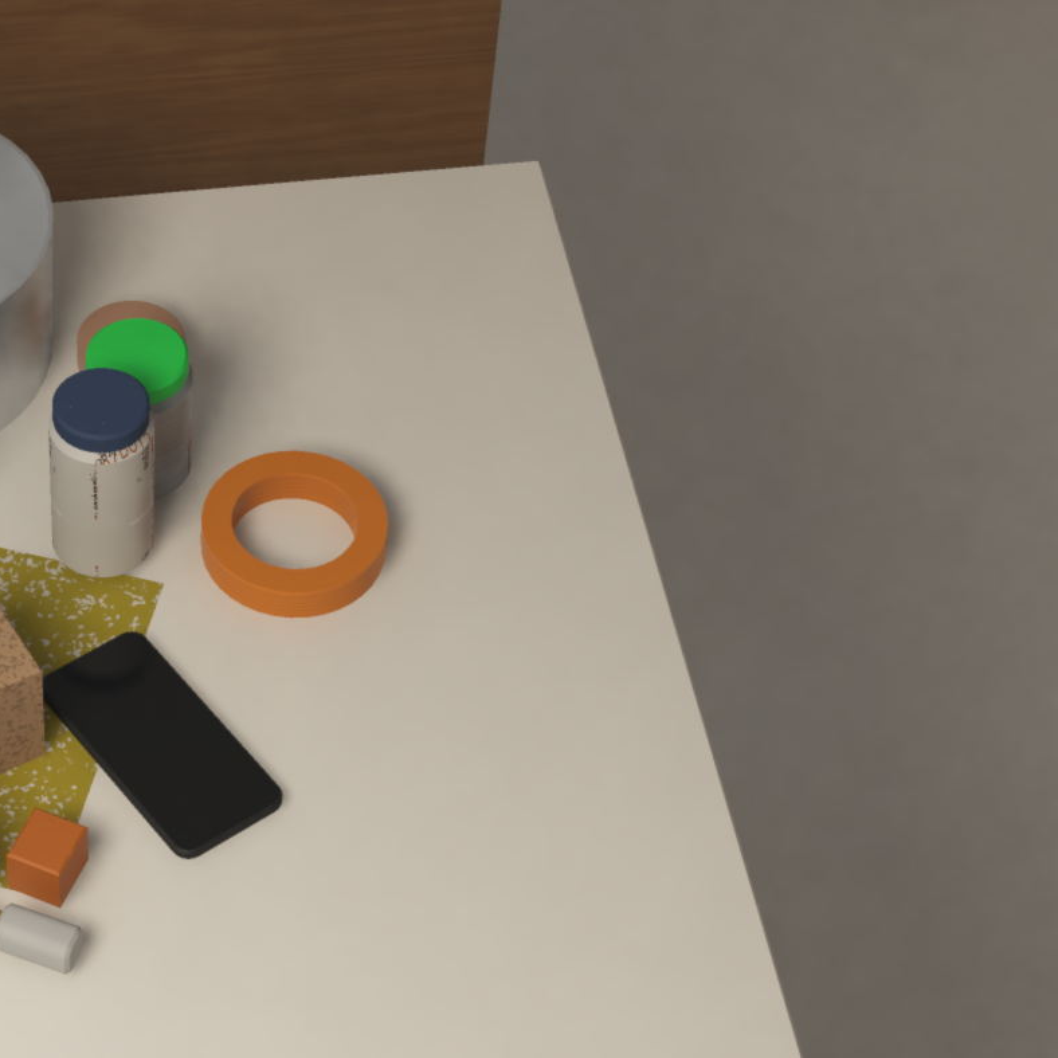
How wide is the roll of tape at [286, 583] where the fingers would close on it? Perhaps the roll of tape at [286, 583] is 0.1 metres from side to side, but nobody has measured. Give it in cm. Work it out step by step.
Depth ≈ 193.1 cm
Edge pixels: (202, 534), (386, 534)
Apparent span = 386 - 202 = 184 px
Focal length ≈ 3230 px
Physical span = depth × apparent span / focal length = 193.1 × 184 / 3230 = 11.0 cm
